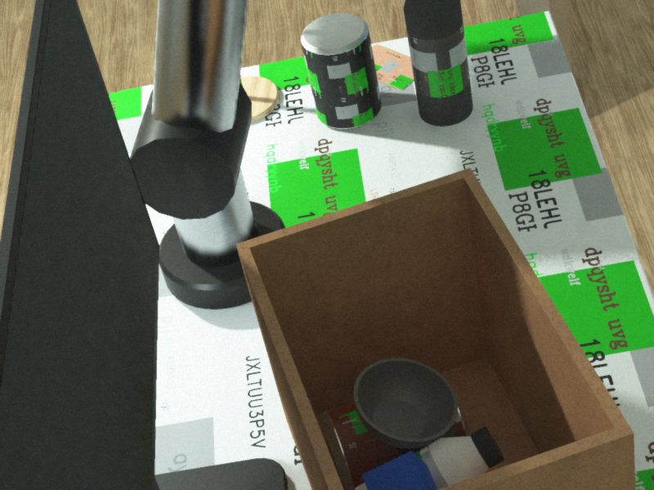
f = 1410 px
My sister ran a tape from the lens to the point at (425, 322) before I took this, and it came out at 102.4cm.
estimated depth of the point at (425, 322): 102.4cm
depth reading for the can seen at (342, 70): 125.2cm
